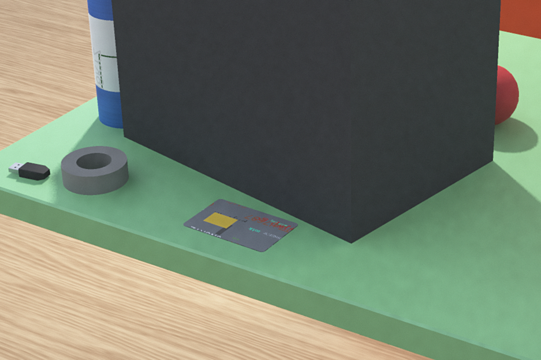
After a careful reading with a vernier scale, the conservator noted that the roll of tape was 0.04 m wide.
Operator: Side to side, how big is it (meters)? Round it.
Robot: 0.04
